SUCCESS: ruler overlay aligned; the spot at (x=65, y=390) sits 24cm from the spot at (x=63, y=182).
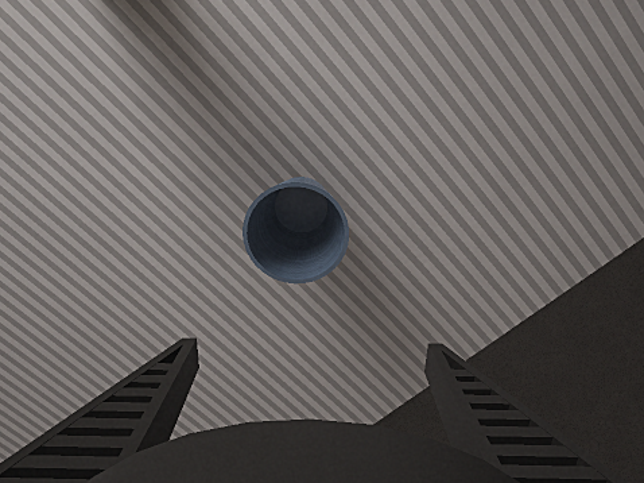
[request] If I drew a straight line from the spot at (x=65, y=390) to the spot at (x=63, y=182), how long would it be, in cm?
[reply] 24 centimeters
